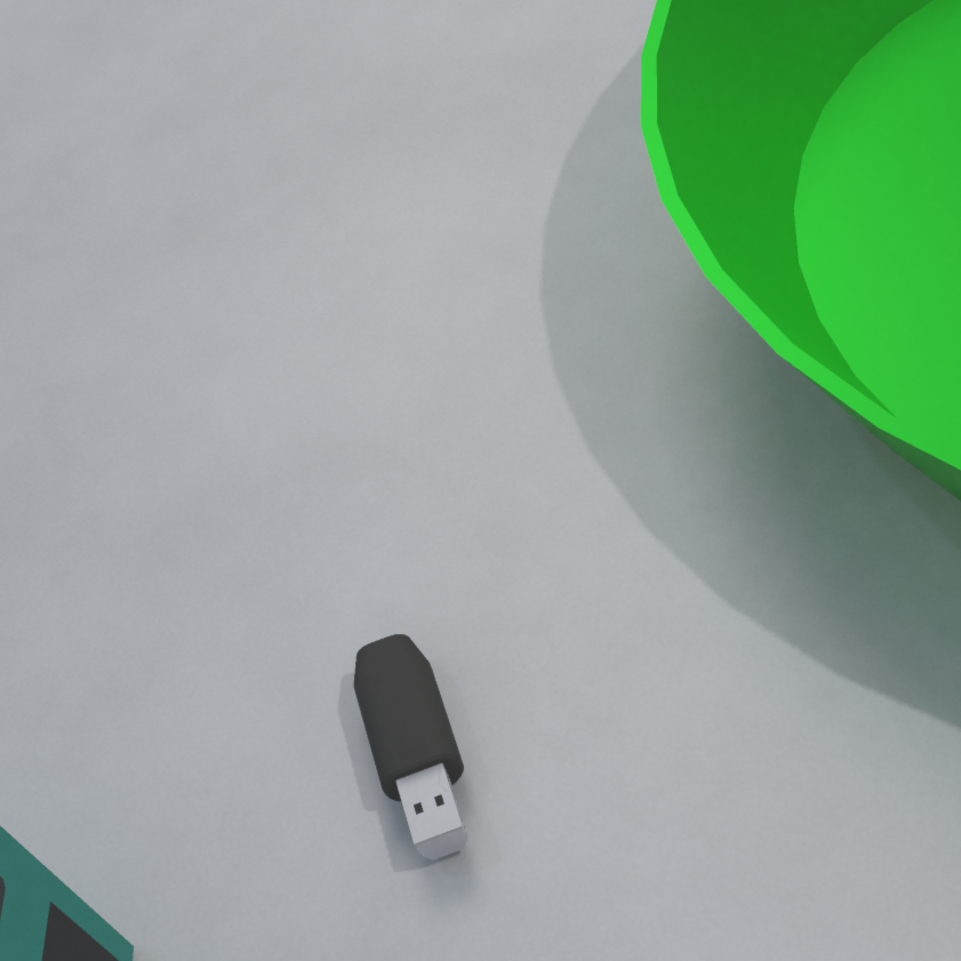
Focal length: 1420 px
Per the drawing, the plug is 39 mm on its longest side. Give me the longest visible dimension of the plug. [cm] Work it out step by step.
Actual size = 3.9 cm (your figure)
There's nothing to calculate: the length is 3.9 cm.
